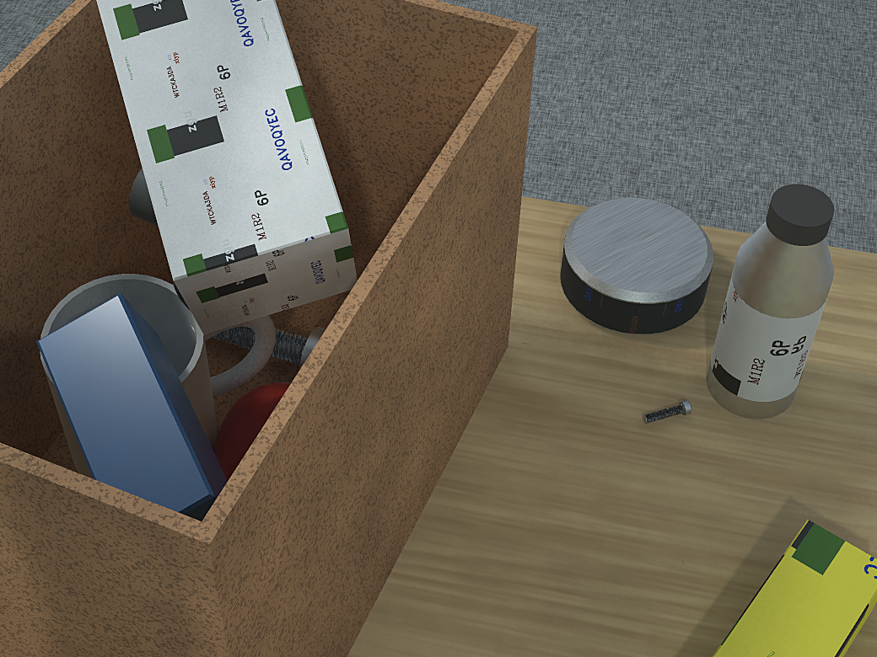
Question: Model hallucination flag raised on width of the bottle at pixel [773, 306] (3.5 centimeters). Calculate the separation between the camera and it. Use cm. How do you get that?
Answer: True size ≈ 4.8 cm
Edges: (728, 286), (821, 315)
Apparent size = √((821 - 728)² + (315 - 286)²) = 97 px
Focal length ≈ 1400 px
Distance = focal length × true size / apparent size = 1400 × 4.8 / 97 = 69.3 cm
